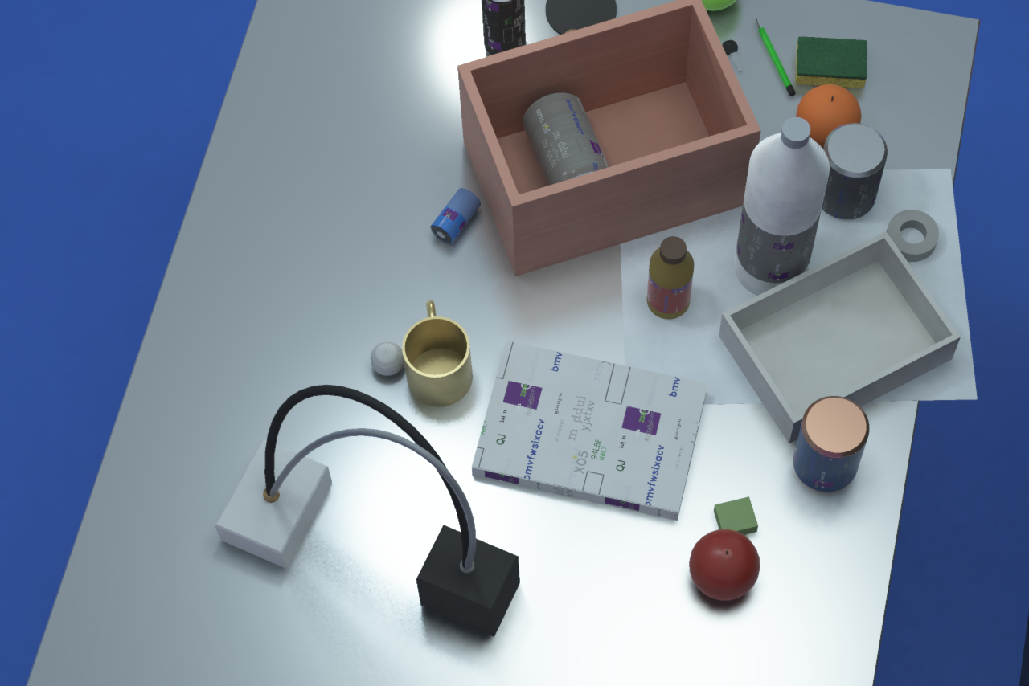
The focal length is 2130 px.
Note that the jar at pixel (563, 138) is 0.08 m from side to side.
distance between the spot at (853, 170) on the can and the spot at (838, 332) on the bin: 0.2 m
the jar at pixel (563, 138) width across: 0.08 m
